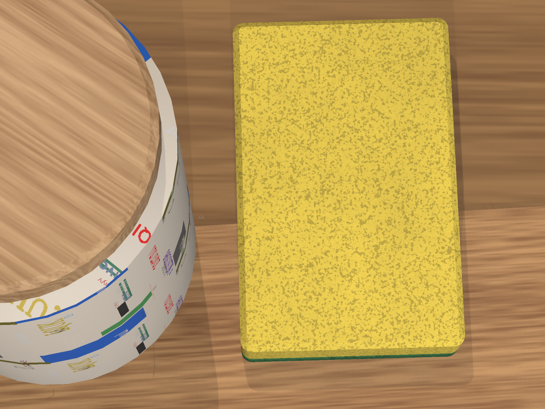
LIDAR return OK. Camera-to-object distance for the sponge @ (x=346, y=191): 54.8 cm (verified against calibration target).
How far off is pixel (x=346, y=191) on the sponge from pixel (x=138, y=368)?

roughly 8.8 cm

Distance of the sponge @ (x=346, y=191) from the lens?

54.8 cm

